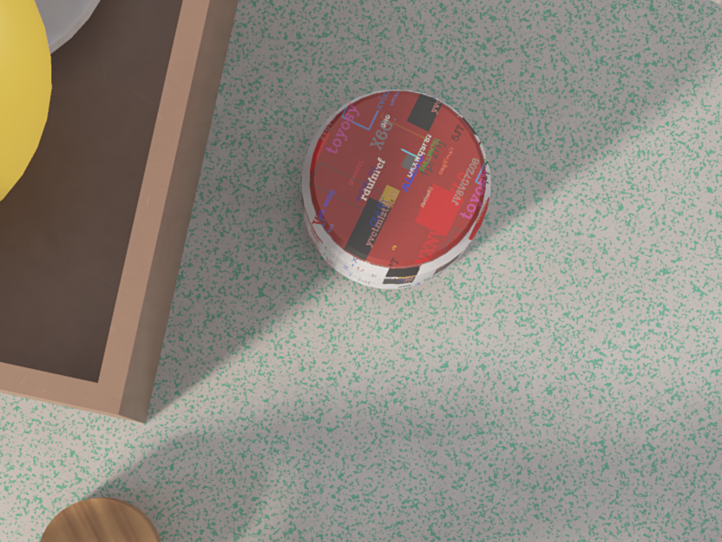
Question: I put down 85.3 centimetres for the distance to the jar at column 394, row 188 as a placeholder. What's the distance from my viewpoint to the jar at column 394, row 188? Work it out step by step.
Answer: True span ≈ 8.2 cm
Opposite edges: (302, 189), (489, 189)
Apparent span = 489 − 302 = 187 px
Focal length ≈ 2480 px
Distance = focal length × true span / apparent span = 2480 × 8.2 / 187 = 108.7 cm
